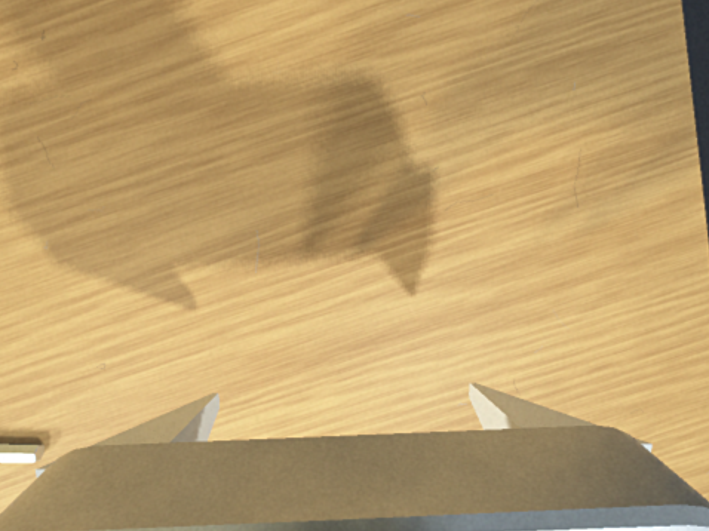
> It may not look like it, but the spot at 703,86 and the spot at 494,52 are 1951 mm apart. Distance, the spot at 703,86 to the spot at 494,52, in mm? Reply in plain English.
I get 1951 millimetres.
